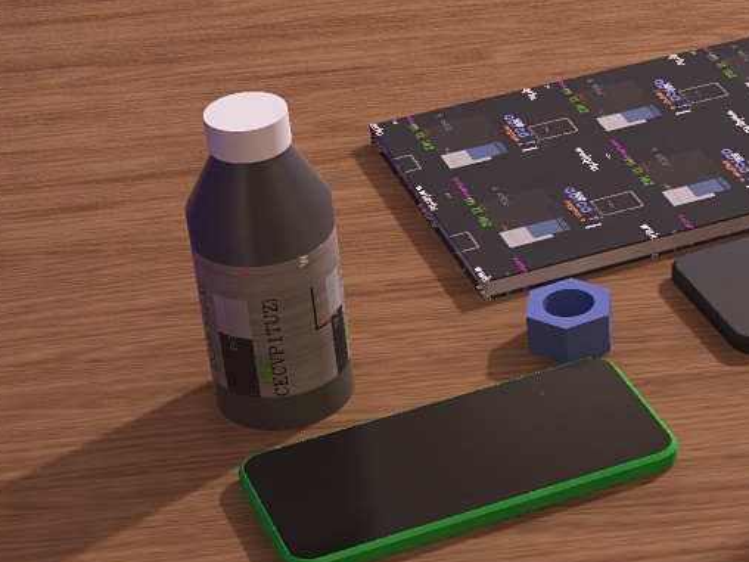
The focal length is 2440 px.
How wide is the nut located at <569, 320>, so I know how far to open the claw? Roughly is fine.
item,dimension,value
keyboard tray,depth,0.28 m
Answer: 0.03 m.
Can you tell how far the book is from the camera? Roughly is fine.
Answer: 1.07 m.
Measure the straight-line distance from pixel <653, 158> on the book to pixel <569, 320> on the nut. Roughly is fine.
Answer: 0.14 m.
